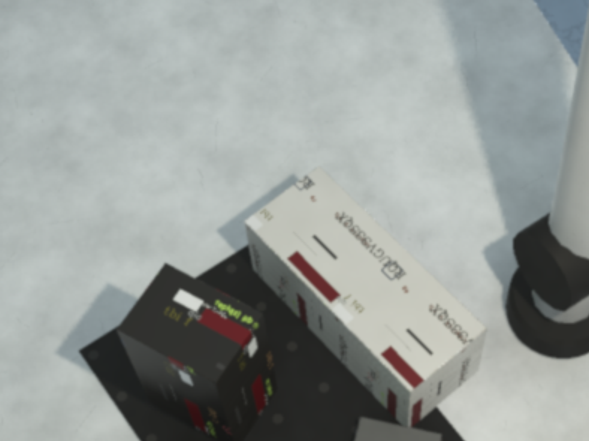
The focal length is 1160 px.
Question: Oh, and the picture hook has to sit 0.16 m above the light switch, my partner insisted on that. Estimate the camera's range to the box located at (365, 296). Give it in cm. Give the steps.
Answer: True size ≈ 22.5 cm
Endpoints: (274, 199), (455, 388)
Apparent size = sqrt((455 - 274)^2 + (388 - 199)^2) = 262 px
Distance = focal length * true size / apparent size = 1160 * 22.5 / 262 = 99.6 cm
